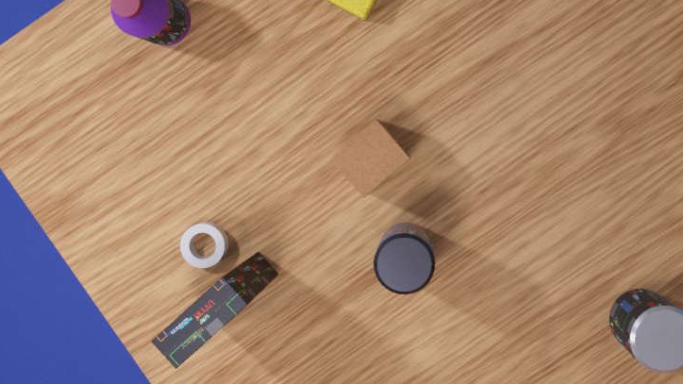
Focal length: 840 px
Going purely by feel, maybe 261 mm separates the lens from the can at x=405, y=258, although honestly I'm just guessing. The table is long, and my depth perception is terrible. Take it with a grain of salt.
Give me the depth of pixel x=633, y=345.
894 mm
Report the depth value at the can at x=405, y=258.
897 mm
